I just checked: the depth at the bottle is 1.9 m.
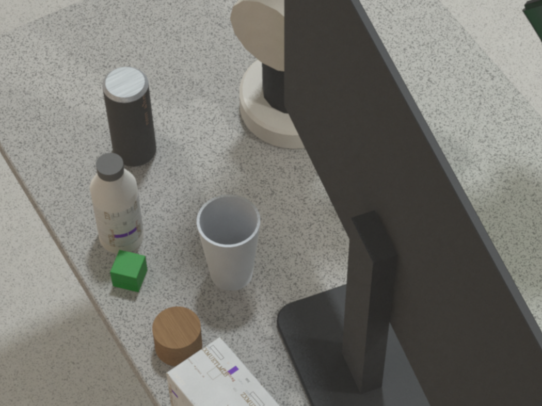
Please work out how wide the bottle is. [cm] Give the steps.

Depth ≈ 190.0 cm (as stated)
Endpoints: (93, 206), (138, 199)
Size in pixels = √((138 - 93)² + (206 - 199)²) = 46 px
Focal length ≈ 1460 px
True size = depth × size in pixels / focal length = 190.0 × 46 / 1460 = 6.0 cm
